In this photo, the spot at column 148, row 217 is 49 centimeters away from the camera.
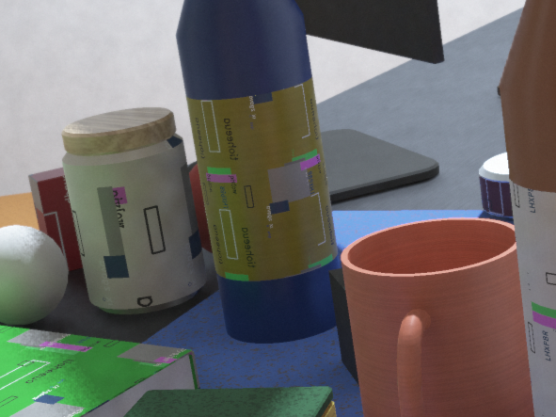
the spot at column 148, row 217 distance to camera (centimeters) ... 49
